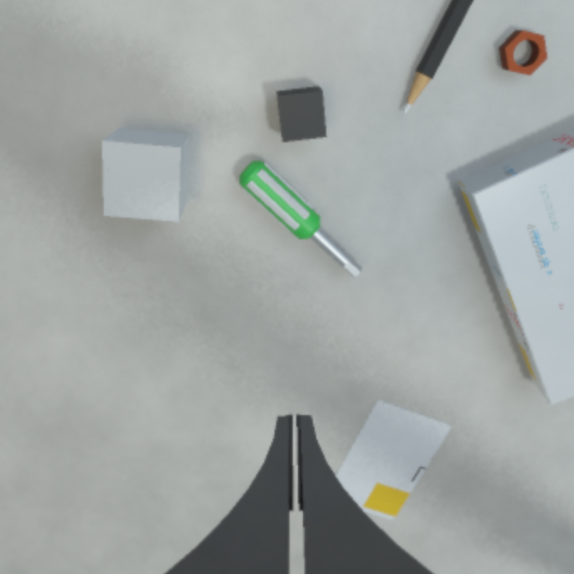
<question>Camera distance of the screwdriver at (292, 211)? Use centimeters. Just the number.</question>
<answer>32.8</answer>
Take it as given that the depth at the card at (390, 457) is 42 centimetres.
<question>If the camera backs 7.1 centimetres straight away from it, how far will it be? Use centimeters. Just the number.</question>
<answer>49.1</answer>
